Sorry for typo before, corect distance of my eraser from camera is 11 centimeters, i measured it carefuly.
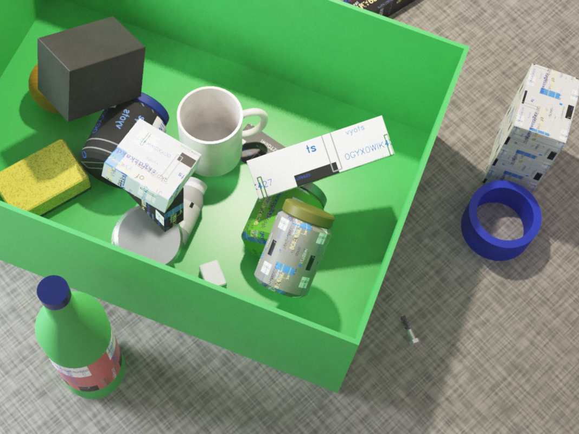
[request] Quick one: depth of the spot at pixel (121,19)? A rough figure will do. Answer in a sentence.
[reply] Seen from the camera, the spot at pixel (121,19) lies at a depth of 139 centimeters.
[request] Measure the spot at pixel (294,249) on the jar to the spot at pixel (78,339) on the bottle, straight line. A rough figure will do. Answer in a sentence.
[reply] As the crow flies, the spot at pixel (294,249) on the jar to the spot at pixel (78,339) on the bottle is 27 centimeters.
